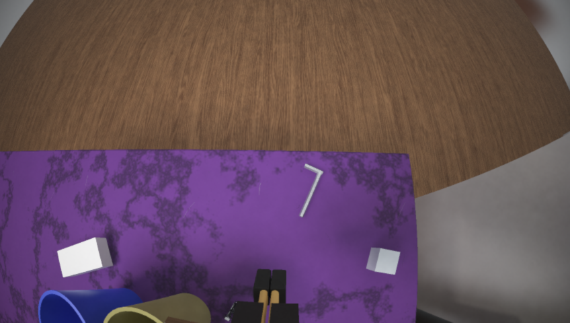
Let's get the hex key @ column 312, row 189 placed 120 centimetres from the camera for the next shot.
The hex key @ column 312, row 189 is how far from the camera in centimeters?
24 centimetres.

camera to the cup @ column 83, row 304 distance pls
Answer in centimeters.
11.2 centimetres.

